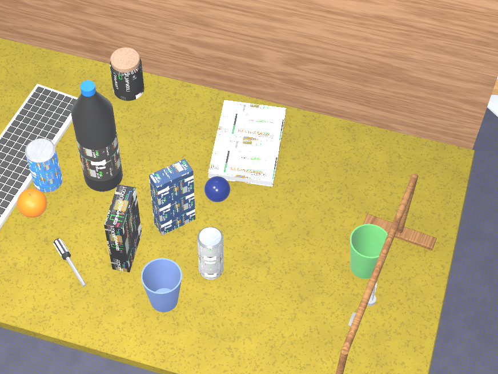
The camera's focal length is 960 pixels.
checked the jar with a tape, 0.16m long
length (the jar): 0.16m.
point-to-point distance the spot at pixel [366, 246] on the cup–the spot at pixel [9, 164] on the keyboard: 1.03m.
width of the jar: 0.09m.
